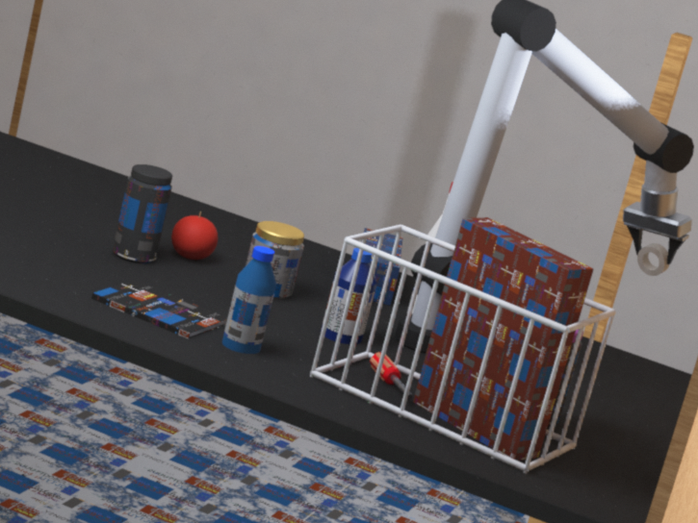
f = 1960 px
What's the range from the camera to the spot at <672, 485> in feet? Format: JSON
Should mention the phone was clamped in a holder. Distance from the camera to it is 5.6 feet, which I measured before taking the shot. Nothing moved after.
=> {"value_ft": 5.6}
